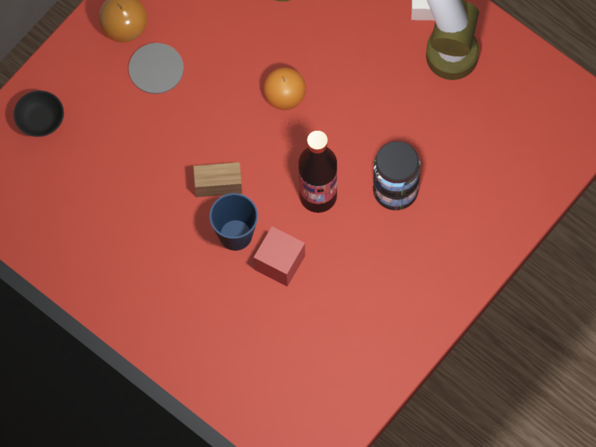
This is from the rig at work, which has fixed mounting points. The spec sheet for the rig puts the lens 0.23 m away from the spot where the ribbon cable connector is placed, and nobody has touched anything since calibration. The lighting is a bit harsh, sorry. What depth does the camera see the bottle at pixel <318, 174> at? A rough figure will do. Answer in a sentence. The distance between the lens and the bottle at pixel <318, 174> is 4.3 m.
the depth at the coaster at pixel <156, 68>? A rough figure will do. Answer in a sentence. The coaster at pixel <156, 68> has a depth from the camera of 4.5 m.
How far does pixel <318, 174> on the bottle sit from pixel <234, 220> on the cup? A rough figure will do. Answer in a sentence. A string stretched from pixel <234, 220> on the cup to pixel <318, 174> on the bottle would measure 0.2 m.
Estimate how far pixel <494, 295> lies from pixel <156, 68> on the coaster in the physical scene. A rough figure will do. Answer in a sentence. Between pixel <156, 68> on the coaster and pixel <494, 295>, the distance is 0.7 m.
